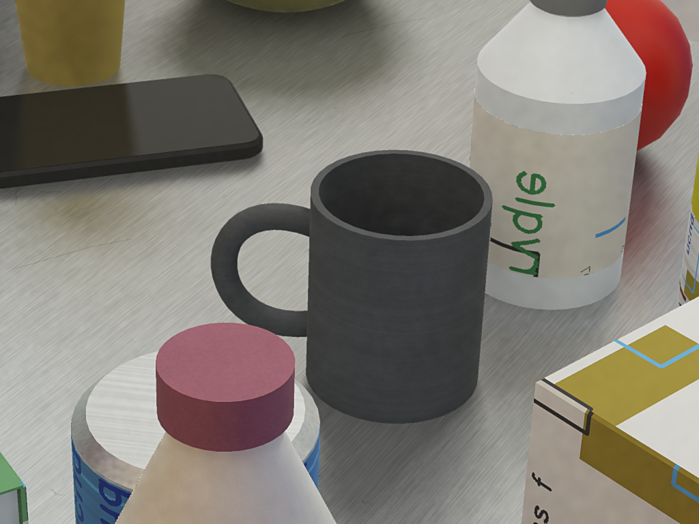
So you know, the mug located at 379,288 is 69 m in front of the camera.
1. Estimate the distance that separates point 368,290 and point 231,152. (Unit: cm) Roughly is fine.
Roughly 21 centimeters.
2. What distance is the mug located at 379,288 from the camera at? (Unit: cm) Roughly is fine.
About 69 centimeters, going by the photo. Is 69 m a typo?
